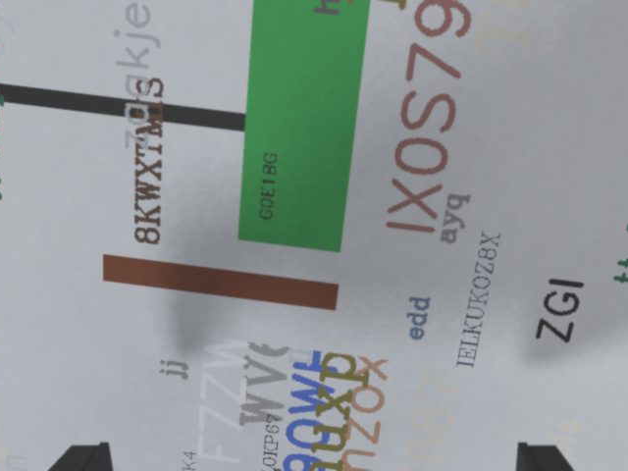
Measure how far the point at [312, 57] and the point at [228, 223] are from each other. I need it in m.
0.047 m
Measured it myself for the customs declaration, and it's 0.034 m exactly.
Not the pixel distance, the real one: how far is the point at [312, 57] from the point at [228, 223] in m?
Straight line: 0.034 m.
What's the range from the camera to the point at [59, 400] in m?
That's 0.136 m.
